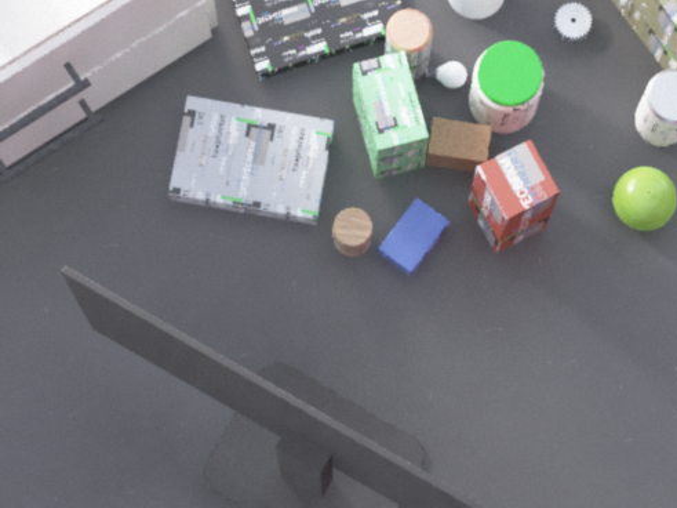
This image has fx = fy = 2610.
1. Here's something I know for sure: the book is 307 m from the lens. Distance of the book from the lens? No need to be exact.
About 307cm, going by the photo. Is 307 m a typo?
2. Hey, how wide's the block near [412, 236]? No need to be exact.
5cm
